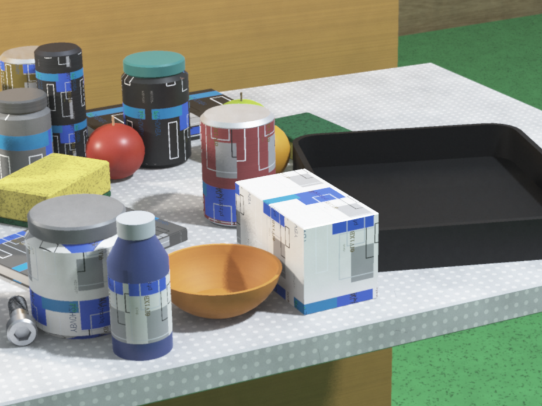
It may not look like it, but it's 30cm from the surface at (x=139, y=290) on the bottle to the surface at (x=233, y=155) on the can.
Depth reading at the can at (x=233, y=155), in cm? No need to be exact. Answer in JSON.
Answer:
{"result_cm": 133}
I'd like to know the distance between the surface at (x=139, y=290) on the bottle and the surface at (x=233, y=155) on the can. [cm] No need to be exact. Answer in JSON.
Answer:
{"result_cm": 30}
